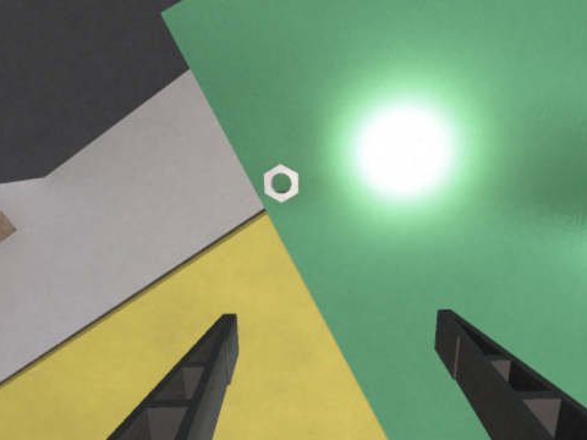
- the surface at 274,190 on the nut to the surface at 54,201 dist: 108.8 centimeters
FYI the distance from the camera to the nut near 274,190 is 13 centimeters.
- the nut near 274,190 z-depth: 13 centimeters
